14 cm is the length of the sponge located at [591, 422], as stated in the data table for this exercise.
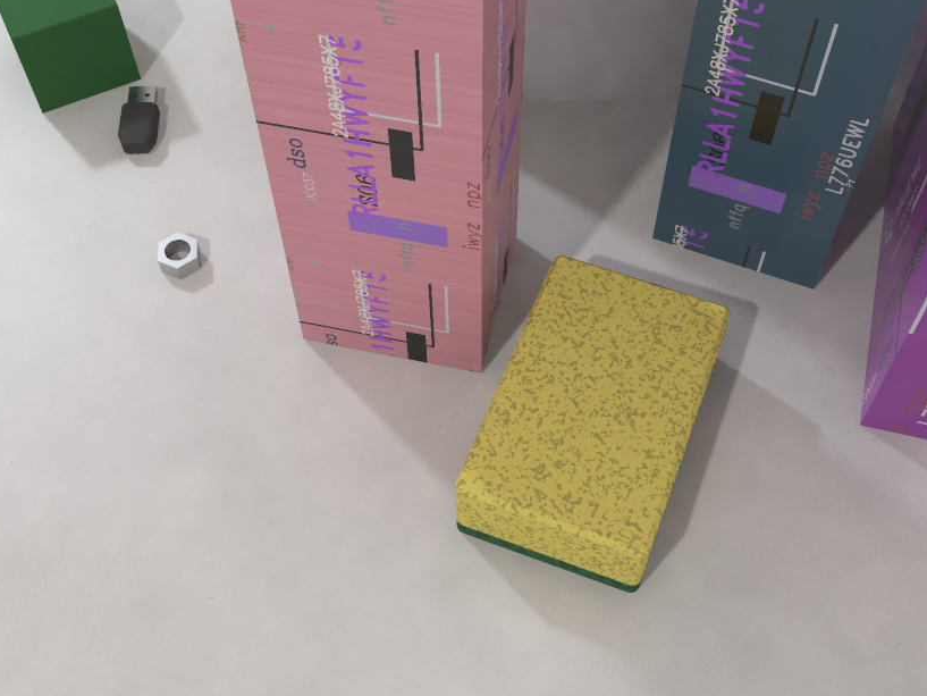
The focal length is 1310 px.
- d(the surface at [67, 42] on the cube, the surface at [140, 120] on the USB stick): 6 cm.
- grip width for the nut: 2 cm.
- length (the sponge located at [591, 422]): 14 cm.
